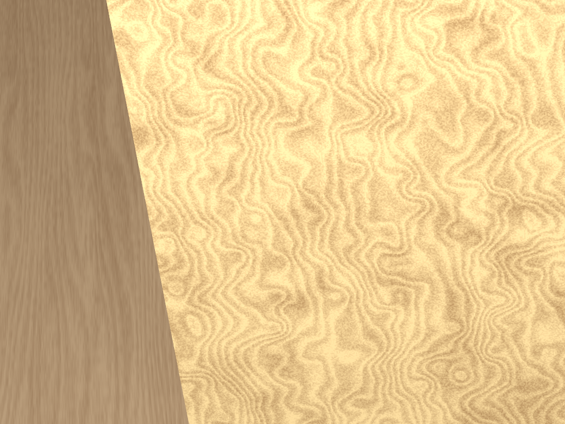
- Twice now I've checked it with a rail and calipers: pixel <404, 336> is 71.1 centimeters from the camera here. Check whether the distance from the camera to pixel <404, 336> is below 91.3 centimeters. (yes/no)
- Yes.
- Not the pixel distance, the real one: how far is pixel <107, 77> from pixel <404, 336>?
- ~76.5 centimeters.
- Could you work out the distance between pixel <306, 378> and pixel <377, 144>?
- ~9.7 centimeters.
